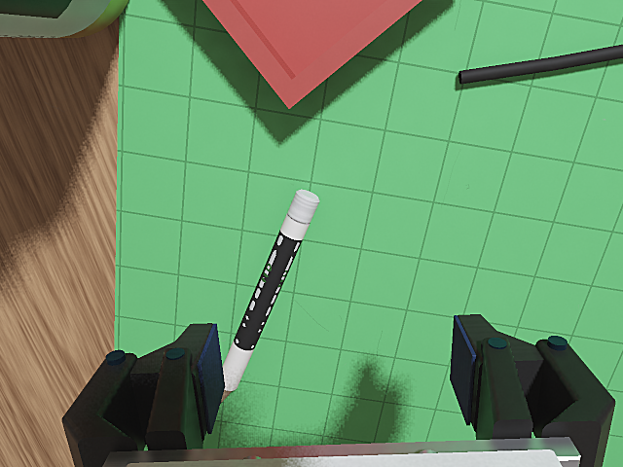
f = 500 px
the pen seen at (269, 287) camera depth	22.1 cm
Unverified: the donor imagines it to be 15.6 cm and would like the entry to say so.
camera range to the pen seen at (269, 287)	22.1 cm
